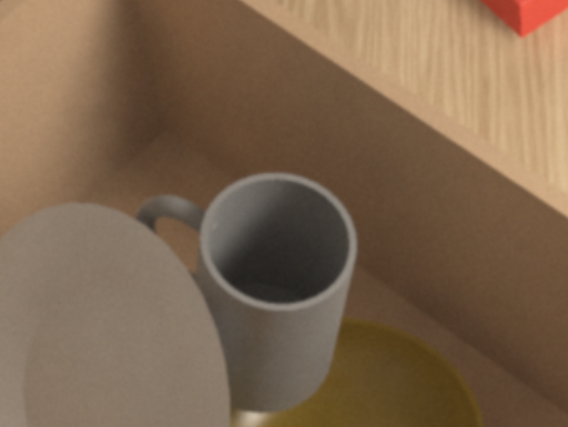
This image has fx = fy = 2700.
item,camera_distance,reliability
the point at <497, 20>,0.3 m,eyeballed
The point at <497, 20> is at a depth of 1.5 m.
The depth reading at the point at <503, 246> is 1.2 m.
